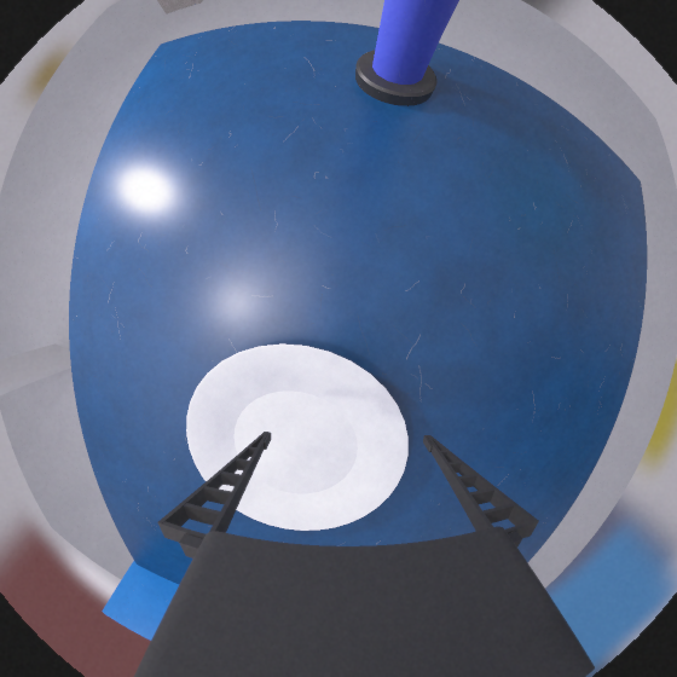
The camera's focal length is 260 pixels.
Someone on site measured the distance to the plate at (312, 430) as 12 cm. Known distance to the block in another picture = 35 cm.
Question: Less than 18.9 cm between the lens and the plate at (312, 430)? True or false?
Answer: true

